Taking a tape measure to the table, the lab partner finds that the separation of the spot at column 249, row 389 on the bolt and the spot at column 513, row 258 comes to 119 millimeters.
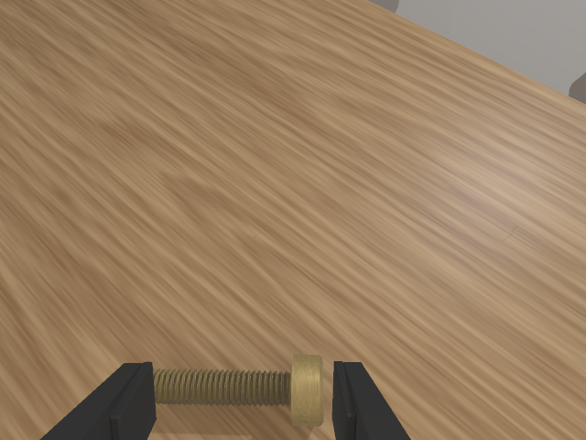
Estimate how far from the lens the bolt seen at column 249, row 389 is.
133 millimeters.

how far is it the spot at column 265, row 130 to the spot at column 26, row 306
135 millimeters.

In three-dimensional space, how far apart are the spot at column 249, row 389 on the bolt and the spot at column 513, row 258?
119 millimeters.

